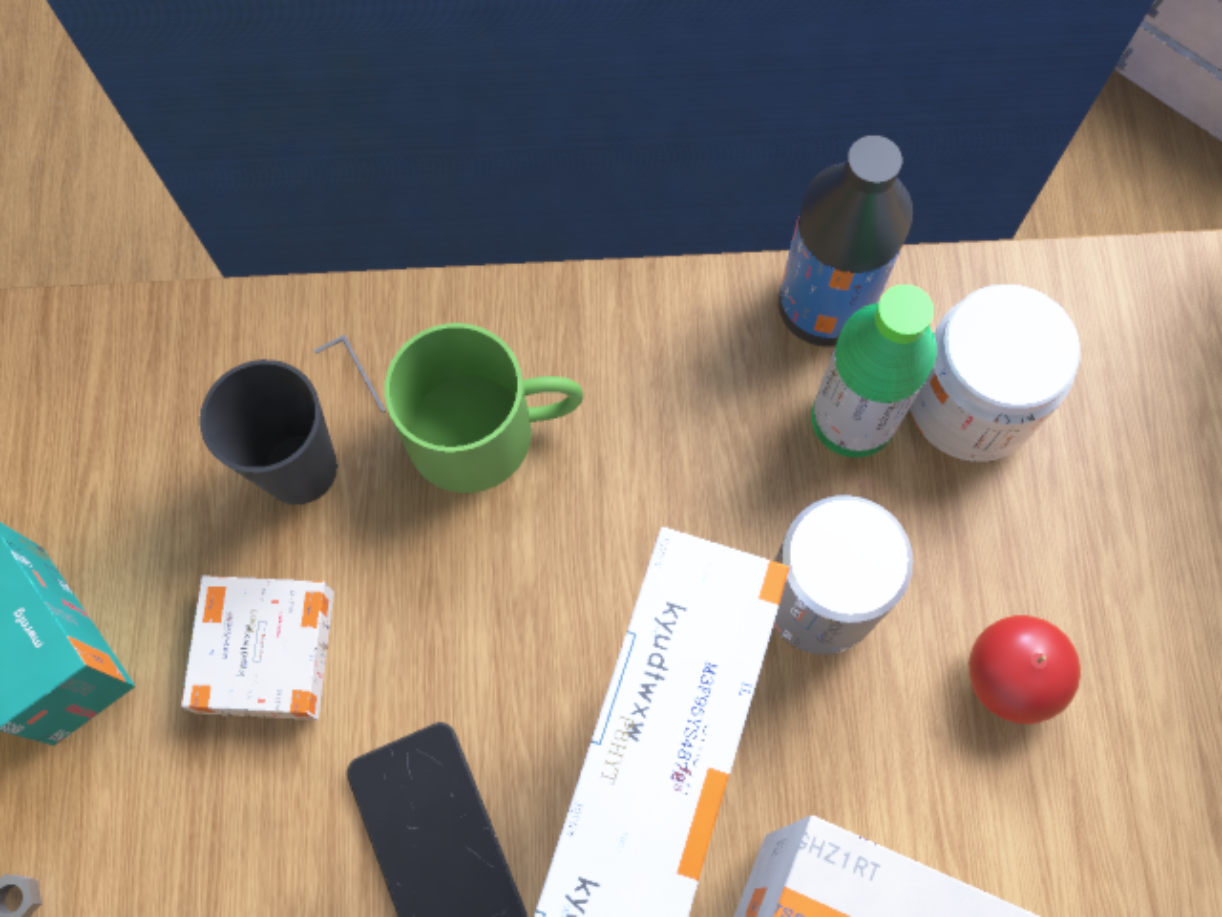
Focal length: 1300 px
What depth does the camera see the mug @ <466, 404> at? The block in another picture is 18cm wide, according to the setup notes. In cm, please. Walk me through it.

Actual span: about 10.5 cm
Edges: (409, 341), (525, 454)
Span in the image = sqrt((525 - 409)^2 + (454 - 341)^2) = 162 px
Distance from the camera = focal length * actual span / span in the image = 1300 * 10.5 / 162 = 84.3 cm
